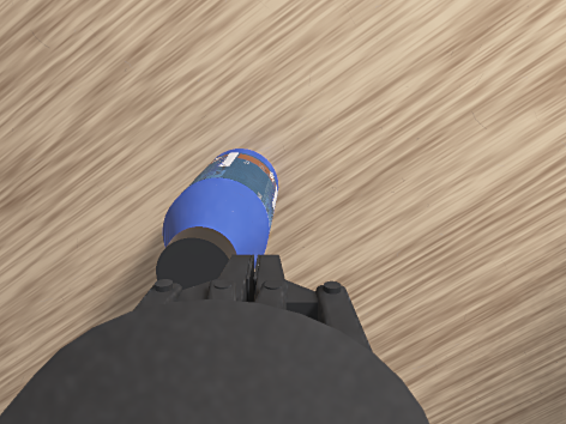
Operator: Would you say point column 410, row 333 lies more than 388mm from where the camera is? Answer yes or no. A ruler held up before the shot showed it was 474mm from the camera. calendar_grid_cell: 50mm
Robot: yes
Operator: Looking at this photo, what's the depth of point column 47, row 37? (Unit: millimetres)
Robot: 406mm
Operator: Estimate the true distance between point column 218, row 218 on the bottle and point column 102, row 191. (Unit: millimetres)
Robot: 215mm
